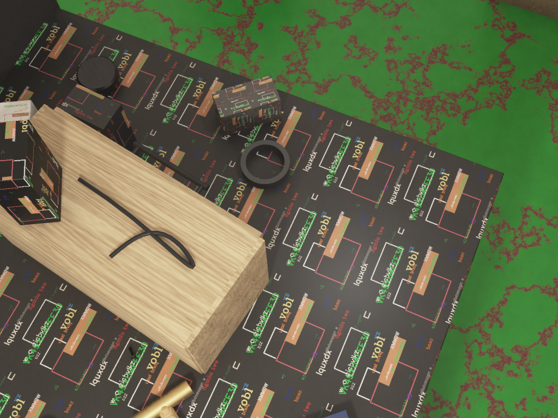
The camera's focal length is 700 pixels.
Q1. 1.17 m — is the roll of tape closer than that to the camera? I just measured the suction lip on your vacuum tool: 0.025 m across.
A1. nope

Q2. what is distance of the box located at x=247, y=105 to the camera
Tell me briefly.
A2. About 1.36 m from the camera.

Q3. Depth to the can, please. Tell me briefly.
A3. Approximately 1.44 m.

